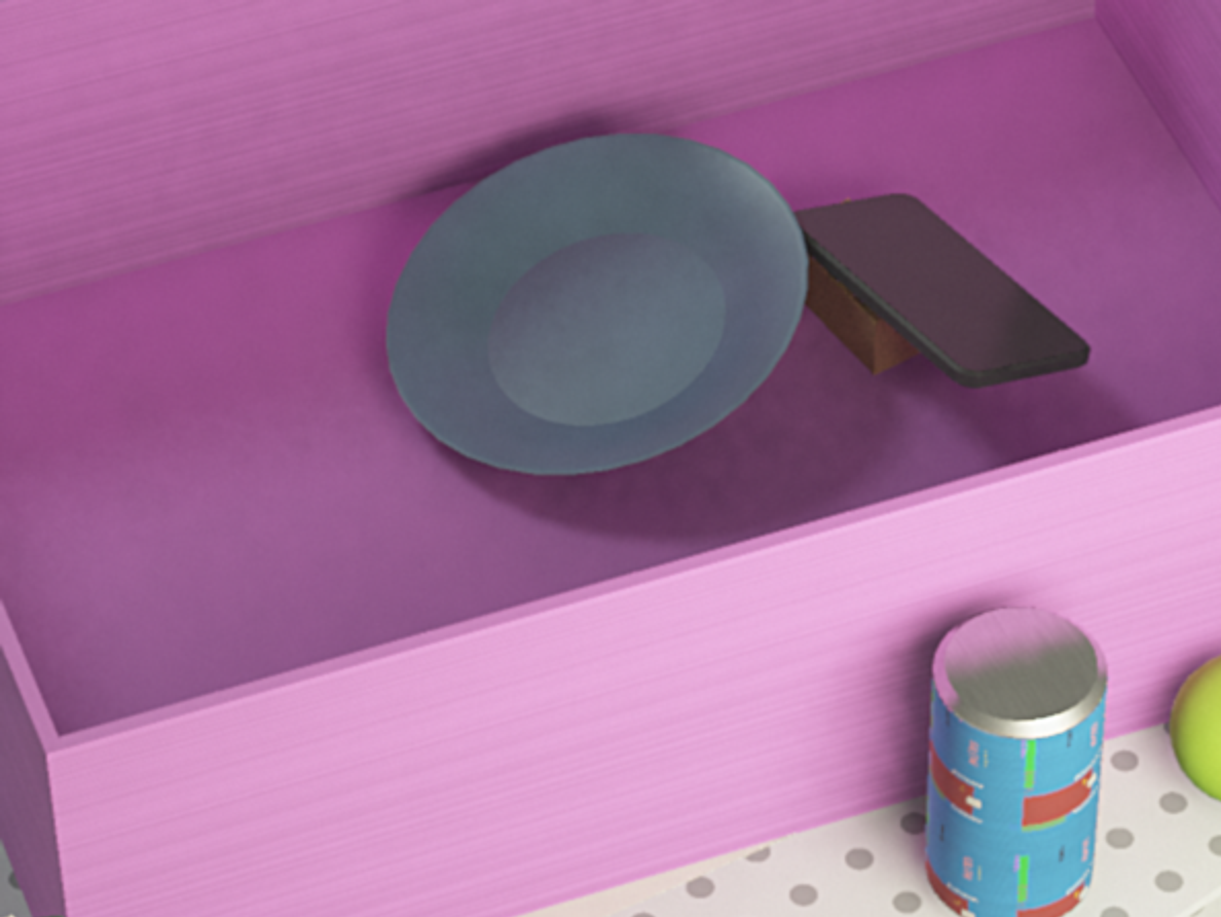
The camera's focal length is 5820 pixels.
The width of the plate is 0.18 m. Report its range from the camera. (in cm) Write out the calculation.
Actual size ≈ 18.0 cm (from the question)
Edges: (398, 383), (797, 223)
Size in pixels = √((797 − 398)² + (383 − 223)²) = 430 px
Distance = focal length × actual size ÷ size in pixels = 5820 × 18.0 ÷ 430 = 243.6 cm
